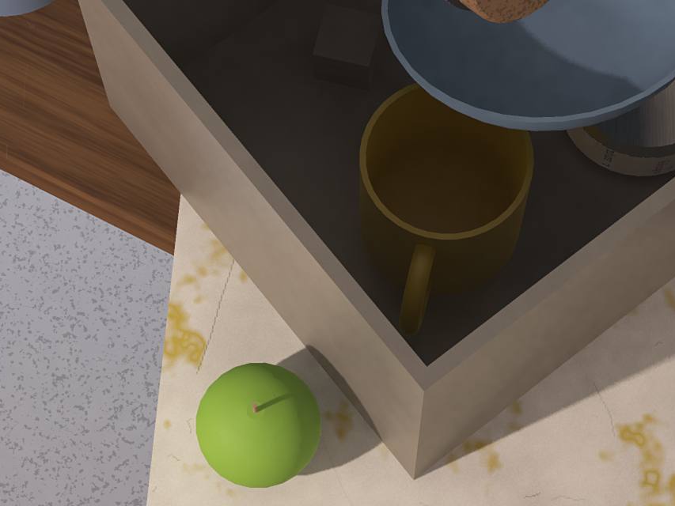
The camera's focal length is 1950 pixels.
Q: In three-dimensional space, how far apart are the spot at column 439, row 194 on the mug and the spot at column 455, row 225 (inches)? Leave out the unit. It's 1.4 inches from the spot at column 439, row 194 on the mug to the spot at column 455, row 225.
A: 1.4
